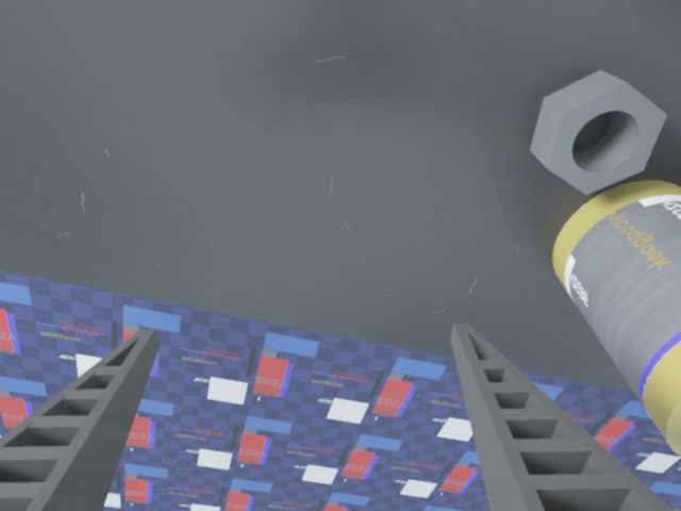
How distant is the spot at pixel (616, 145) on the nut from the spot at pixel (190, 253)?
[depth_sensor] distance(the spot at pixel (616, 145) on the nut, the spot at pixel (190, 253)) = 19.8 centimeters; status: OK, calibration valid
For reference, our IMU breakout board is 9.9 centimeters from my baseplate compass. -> 19.8 centimeters
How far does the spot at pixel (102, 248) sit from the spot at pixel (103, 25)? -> 10.5 centimeters
